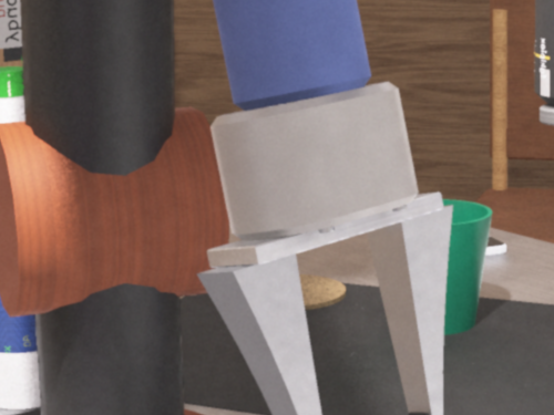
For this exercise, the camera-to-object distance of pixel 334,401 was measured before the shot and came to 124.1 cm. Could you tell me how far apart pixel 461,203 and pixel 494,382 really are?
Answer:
around 22.8 cm
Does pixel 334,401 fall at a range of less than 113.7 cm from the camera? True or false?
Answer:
false
